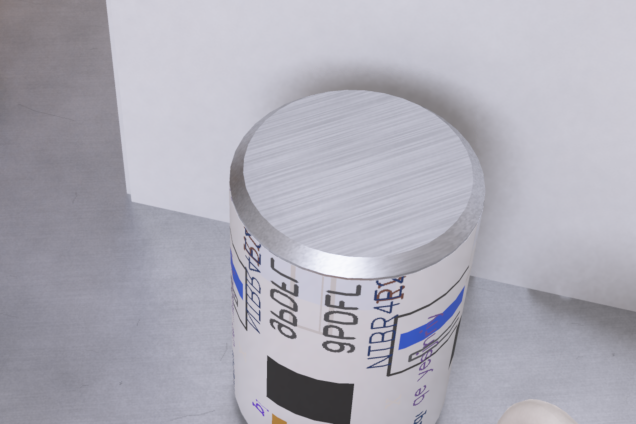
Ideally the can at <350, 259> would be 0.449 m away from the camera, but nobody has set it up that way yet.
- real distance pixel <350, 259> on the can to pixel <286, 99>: 0.11 m.
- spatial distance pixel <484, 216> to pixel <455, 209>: 0.103 m.
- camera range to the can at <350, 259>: 0.349 m.
